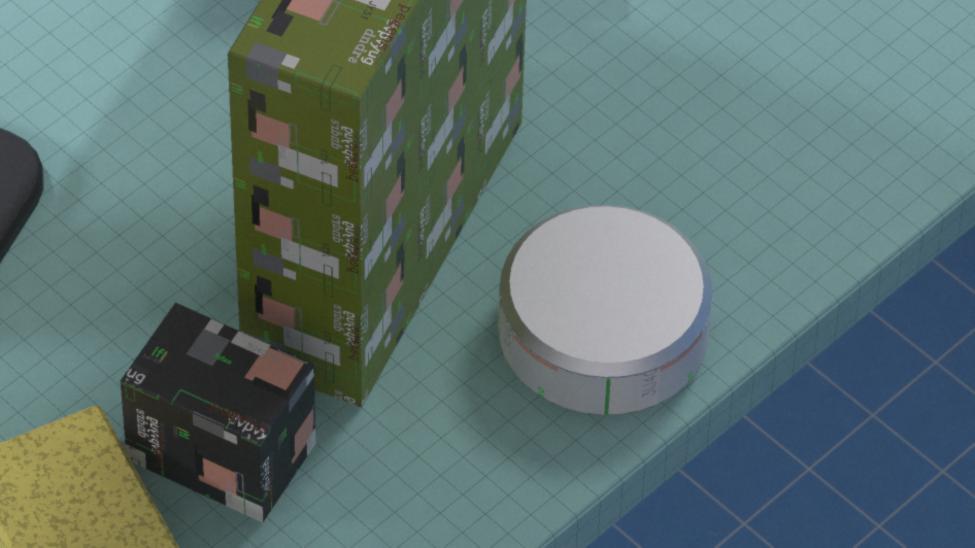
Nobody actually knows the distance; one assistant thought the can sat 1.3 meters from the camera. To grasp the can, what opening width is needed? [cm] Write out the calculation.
Depth ~ 181.7 cm
Edge pixels: (499, 299), (709, 320)
Size in the image = sqrt((709 - 499)**2 + (320 - 299)**2) = 211 px
Focal length ~ 4580 px
Actual size = depth * size in the image / focal length = 181.7 * 211 / 4580 = 8.4 cm
